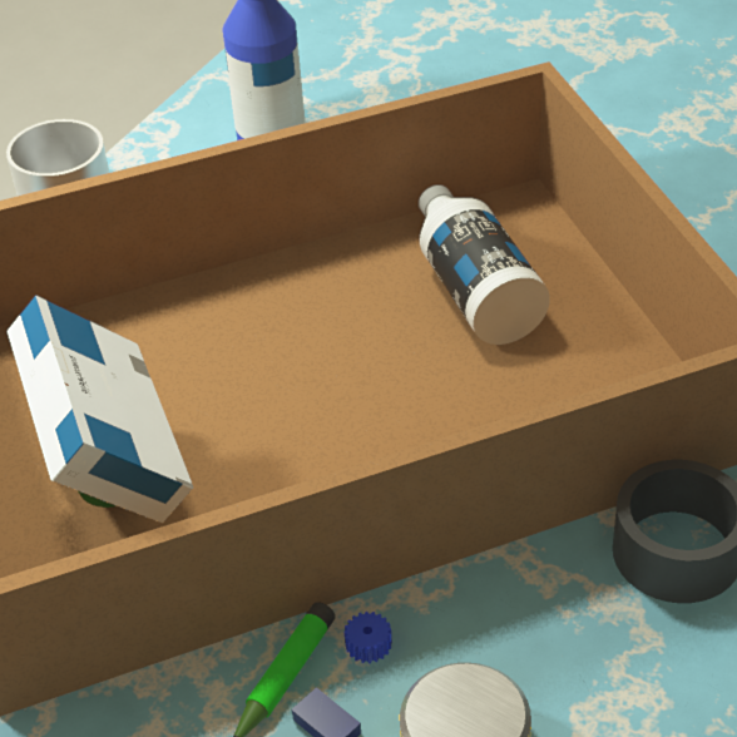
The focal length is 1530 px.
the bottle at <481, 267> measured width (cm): 6.6
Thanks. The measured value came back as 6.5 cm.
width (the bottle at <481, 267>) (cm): 6.5
